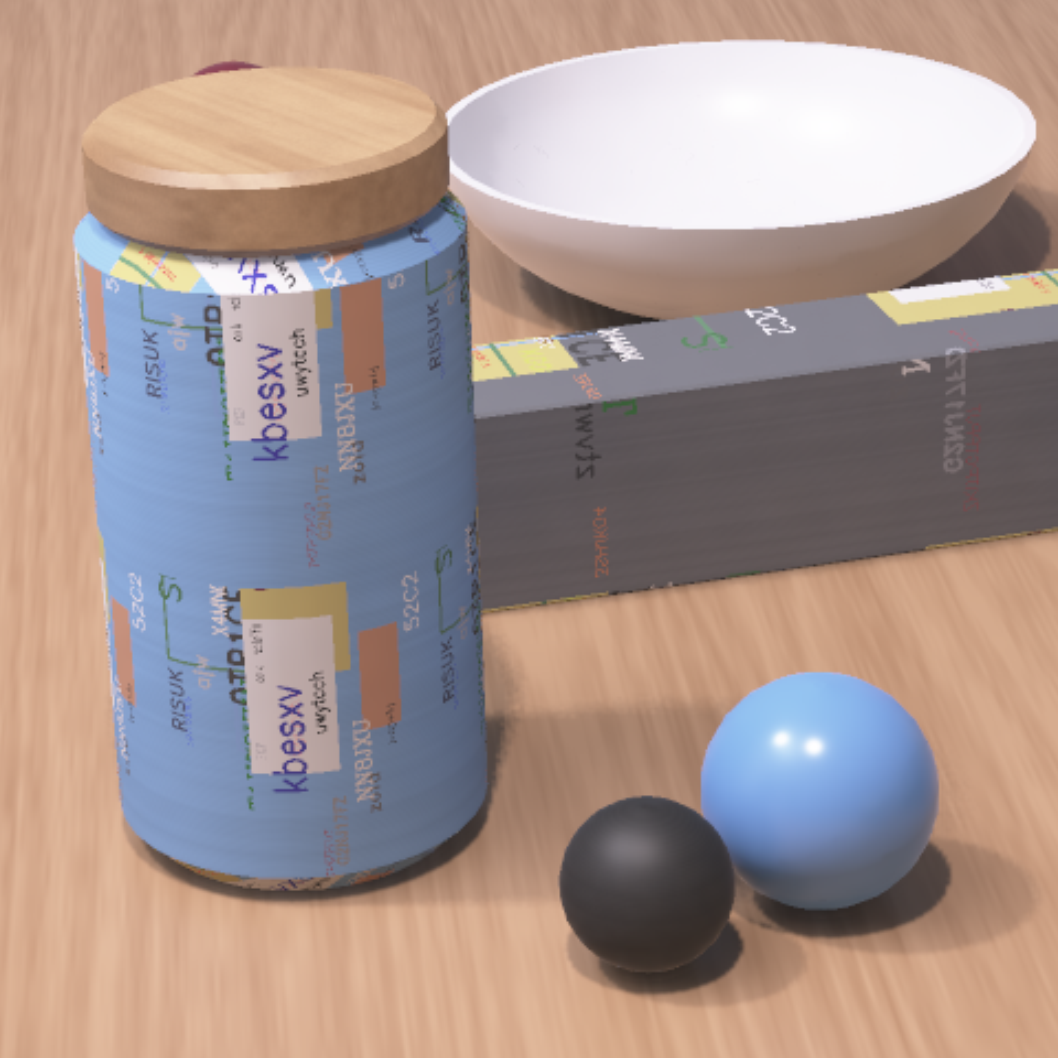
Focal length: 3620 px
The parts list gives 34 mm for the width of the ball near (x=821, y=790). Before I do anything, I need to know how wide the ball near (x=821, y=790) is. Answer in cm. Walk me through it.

Real span = 3.4 cm (as stated)
No estimate is needed, so the answer is 3.4 cm.
